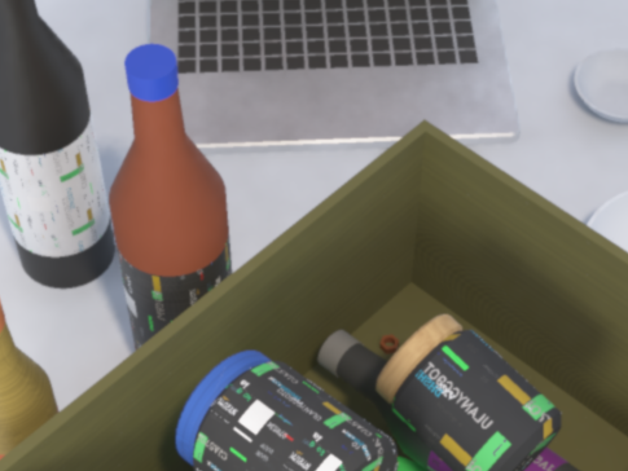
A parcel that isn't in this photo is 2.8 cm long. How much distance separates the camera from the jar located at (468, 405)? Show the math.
True size ≈ 7.0 cm
Endpoints: (427, 444), (506, 362)
Size in pixels = √((506 − 427)² + (444 − 362)²) = 114 px
Focal length ≈ 1380 px
Depth = focal length × true size / size in pixels = 1380 × 7.0 / 114 = 84.7 cm
